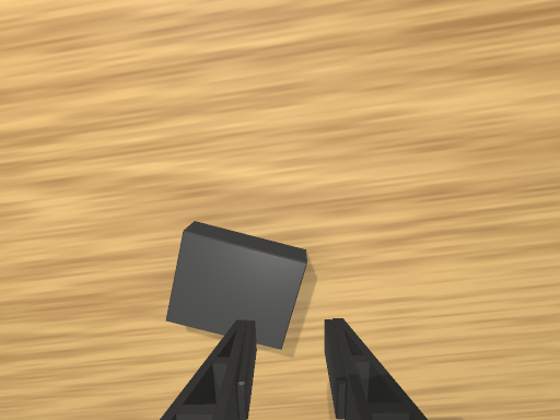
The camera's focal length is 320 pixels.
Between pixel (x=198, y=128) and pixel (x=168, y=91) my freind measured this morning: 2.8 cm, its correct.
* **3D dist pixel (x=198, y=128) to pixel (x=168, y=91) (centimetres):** 2.8
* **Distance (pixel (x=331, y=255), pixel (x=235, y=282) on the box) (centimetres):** 6.7
